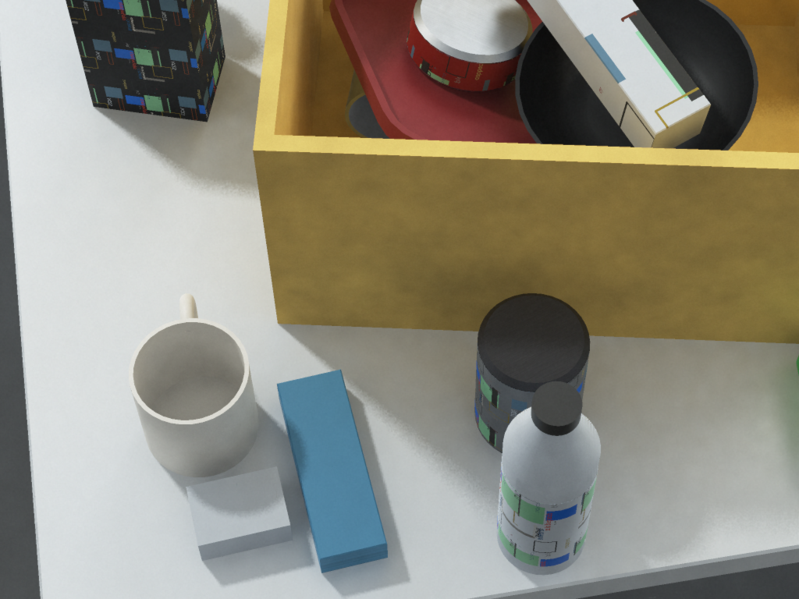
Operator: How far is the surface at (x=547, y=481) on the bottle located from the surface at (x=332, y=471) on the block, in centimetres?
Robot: 19.2 cm
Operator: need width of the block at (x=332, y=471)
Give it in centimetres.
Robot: 4.6 cm
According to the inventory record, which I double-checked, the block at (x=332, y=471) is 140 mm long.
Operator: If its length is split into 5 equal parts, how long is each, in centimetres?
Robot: 2.8 cm
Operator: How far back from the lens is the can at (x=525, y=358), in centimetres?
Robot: 123.9 cm
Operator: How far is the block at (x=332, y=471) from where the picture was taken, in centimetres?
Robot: 129.5 cm
